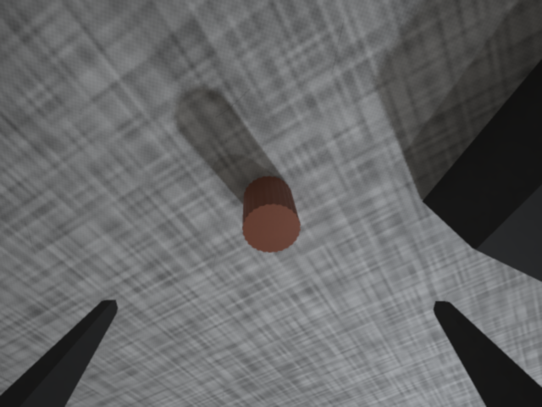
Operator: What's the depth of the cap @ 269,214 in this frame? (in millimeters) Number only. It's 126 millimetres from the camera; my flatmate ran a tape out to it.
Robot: 126
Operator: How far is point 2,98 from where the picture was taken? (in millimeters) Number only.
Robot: 124
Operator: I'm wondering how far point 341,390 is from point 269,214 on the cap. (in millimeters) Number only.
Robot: 202
